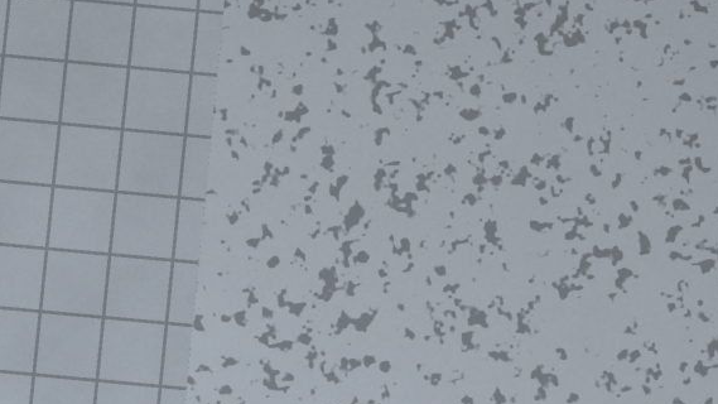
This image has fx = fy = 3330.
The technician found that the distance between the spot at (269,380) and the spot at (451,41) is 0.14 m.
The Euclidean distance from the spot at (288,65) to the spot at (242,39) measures 0.02 m.
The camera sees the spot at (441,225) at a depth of 1.21 m.
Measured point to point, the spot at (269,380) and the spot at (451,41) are 0.14 m apart.
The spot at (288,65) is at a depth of 1.21 m.
